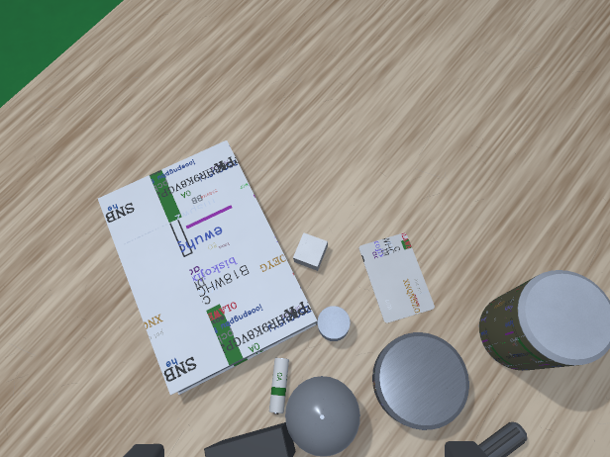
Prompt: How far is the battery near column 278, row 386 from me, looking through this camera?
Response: The scene depth at the battery near column 278, row 386 is 444 millimeters.

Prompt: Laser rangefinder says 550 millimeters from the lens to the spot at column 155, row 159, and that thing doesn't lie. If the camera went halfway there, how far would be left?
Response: It works out to 275 millimeters.

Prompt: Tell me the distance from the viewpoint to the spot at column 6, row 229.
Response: The depth of the spot at column 6, row 229 is 530 millimeters.

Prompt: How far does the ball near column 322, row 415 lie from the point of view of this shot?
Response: The camera is separated from the ball near column 322, row 415 by 386 millimeters.

